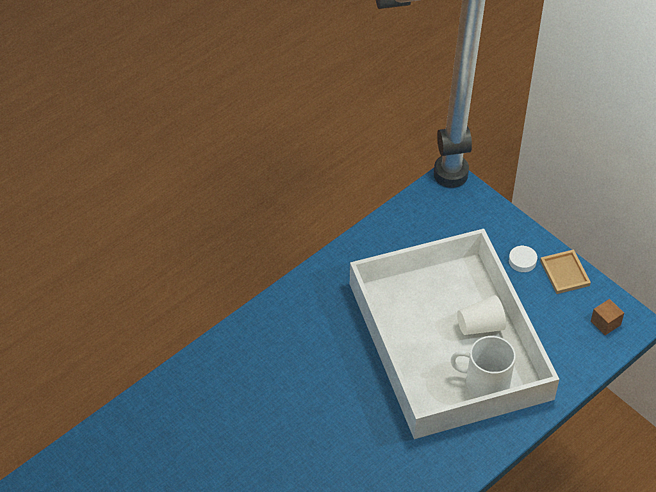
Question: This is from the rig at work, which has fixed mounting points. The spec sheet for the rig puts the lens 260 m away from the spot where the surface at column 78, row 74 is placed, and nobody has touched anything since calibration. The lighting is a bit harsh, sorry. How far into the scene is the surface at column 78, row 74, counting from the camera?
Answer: Roughly 4.69 m. The 260 m figure must have the wrong number or unit.

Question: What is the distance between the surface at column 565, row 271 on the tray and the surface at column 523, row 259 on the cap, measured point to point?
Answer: 0.09 m

